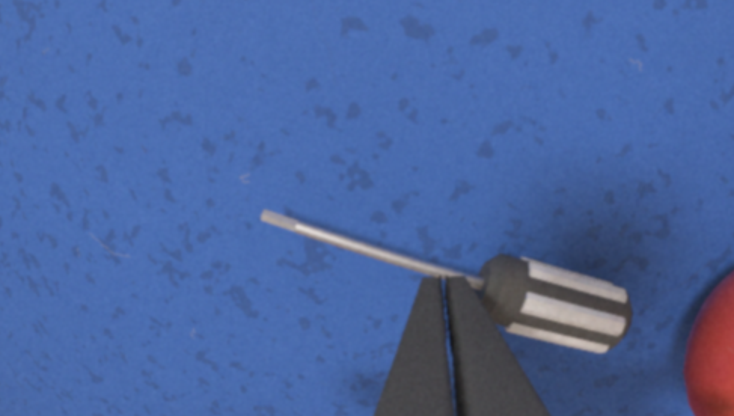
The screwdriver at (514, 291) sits 4 in from the camera.
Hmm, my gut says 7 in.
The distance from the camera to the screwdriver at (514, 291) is 4 in.
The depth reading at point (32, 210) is 6 in.
